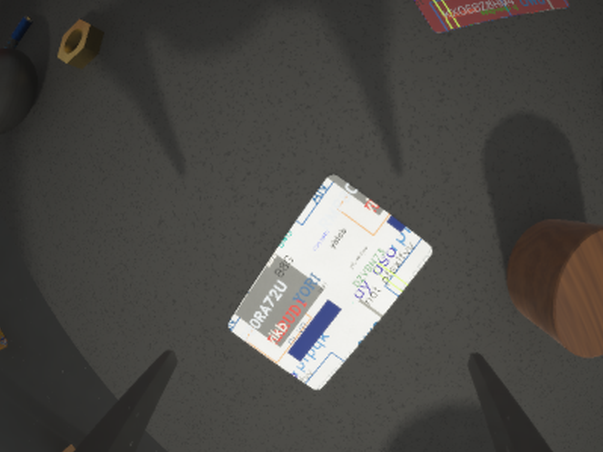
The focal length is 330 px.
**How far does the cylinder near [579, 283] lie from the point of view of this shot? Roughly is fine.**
8 cm.

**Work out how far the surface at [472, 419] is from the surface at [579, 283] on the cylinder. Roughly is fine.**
10 cm.

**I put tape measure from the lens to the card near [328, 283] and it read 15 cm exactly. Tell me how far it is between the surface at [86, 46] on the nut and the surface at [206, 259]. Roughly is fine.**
15 cm.

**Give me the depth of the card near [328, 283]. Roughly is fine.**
15 cm.

